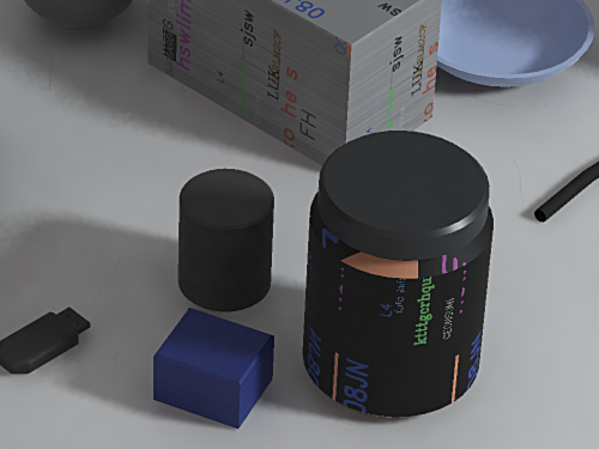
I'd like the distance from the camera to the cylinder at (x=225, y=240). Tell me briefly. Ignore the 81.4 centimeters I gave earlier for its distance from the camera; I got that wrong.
Depth: 124.5 centimeters.
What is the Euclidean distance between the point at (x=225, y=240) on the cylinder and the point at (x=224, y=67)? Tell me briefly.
Approximately 14.8 centimeters.
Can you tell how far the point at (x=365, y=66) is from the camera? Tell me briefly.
Somewhere near 131.6 centimeters.
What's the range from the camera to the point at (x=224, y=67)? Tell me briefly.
Maybe 136.9 centimeters.
